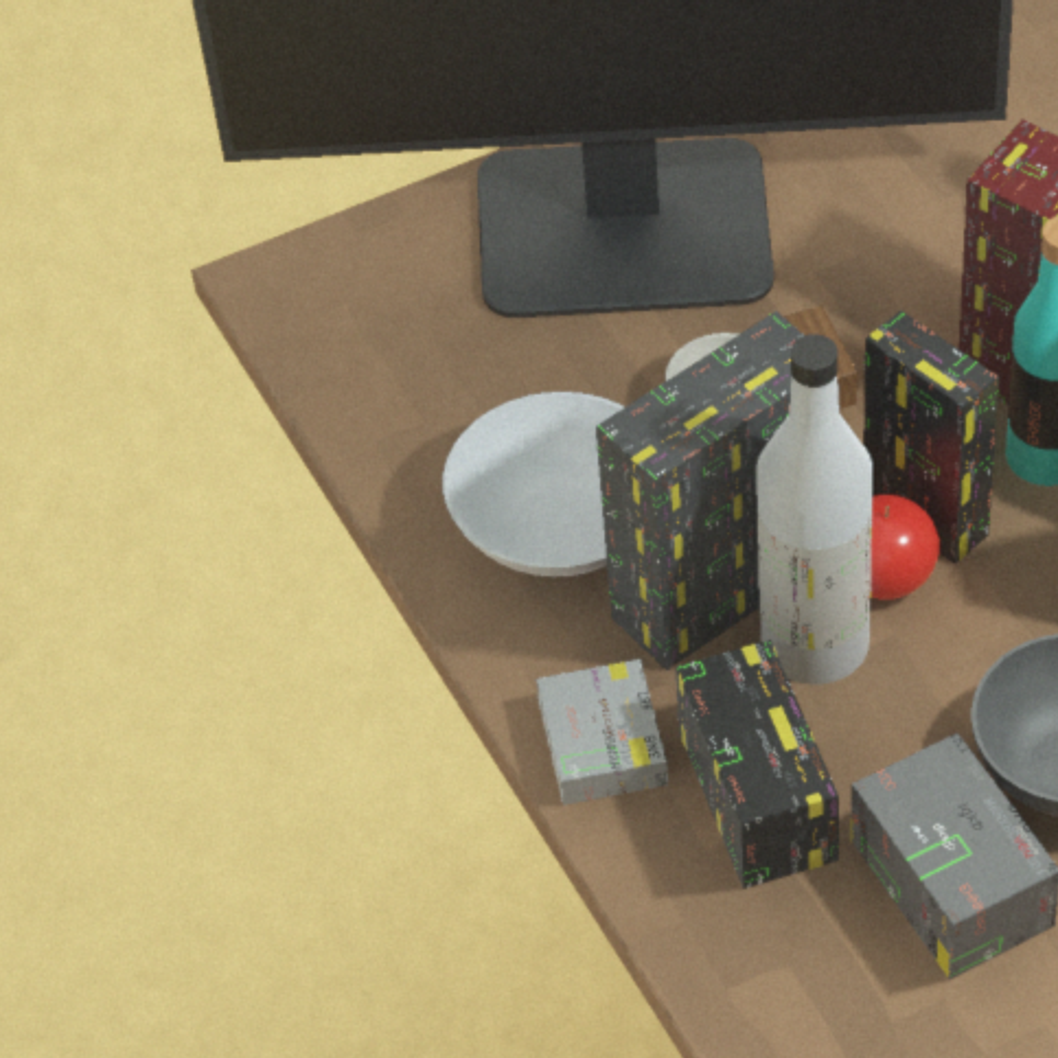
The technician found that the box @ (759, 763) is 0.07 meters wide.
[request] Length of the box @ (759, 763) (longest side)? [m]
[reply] About 0.13 meters.
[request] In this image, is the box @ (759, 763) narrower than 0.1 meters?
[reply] Yes.
